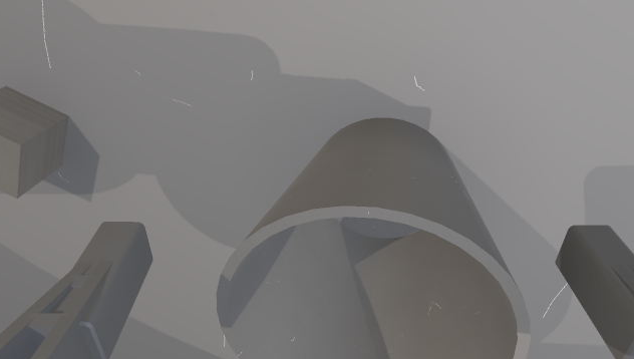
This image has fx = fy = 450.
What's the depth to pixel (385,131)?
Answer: 0.155 metres
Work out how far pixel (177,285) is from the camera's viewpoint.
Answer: 0.244 metres
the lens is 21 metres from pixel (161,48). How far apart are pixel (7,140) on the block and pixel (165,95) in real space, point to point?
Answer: 0.061 metres
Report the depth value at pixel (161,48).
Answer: 21 metres can't be right. It looks like about 0.176 metres.
